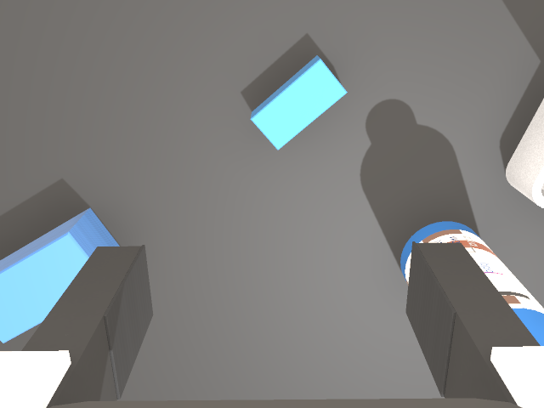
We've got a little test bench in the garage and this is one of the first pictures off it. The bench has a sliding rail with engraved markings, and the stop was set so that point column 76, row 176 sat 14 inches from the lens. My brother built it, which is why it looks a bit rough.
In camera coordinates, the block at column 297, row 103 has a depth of 12 inches.
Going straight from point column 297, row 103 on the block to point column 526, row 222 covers 8 inches.
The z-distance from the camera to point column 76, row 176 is 14 inches.
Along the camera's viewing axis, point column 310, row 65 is 12 inches out.
